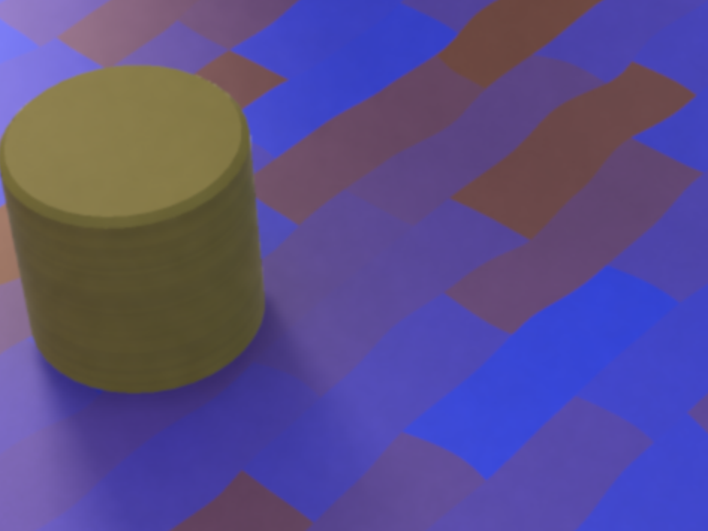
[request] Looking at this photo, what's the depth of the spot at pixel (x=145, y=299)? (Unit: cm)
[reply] 22.9
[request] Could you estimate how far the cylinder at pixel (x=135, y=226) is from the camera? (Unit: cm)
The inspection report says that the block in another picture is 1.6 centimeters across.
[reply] 22.2
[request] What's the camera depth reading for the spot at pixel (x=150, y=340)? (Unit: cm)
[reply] 23.4
